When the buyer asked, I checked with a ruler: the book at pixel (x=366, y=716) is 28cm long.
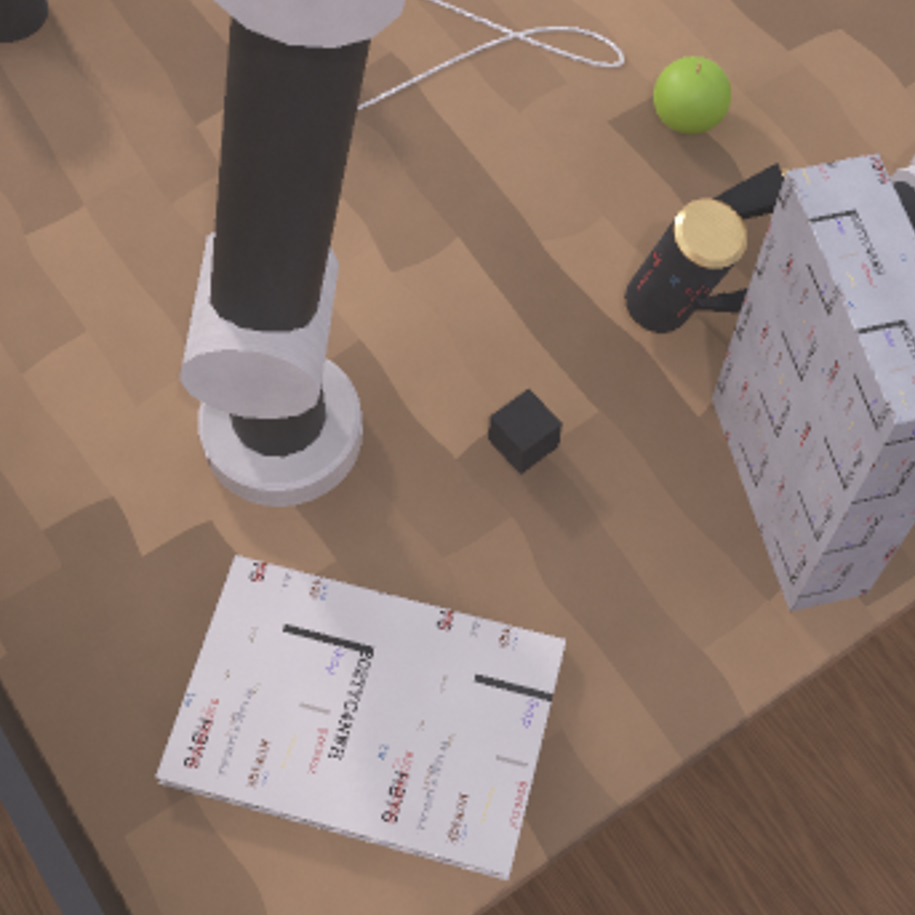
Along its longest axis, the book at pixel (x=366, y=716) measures 28cm.
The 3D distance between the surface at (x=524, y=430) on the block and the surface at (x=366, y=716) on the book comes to 28cm.
